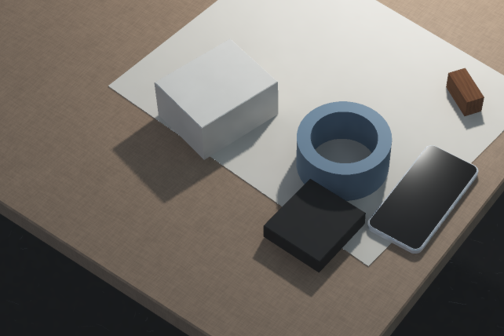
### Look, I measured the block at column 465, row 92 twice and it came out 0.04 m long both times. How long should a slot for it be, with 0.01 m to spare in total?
0.05 m.

